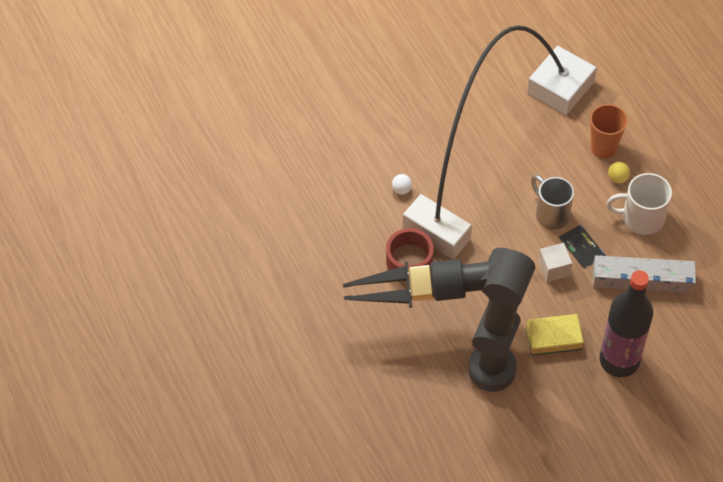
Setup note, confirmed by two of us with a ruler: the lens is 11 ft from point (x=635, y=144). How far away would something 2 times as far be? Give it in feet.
22 ft

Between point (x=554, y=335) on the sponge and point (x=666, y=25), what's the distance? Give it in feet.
2.6 ft

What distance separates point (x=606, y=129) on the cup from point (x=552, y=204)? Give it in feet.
0.8 ft

